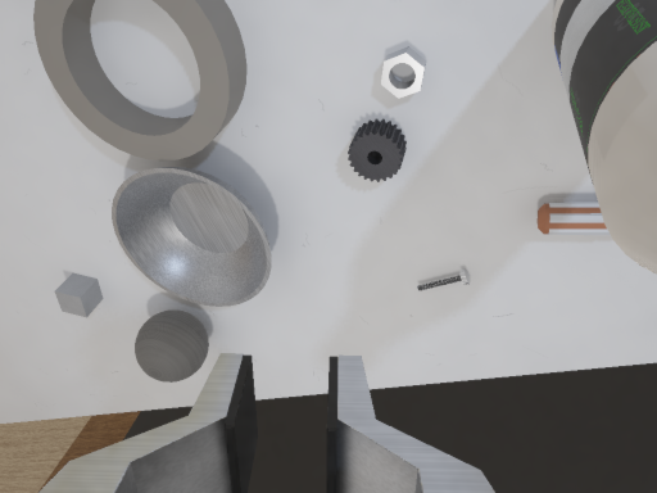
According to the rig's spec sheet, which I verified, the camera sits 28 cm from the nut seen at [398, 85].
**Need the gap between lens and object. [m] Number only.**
0.28

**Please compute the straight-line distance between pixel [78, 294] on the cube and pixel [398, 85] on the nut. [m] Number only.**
0.327

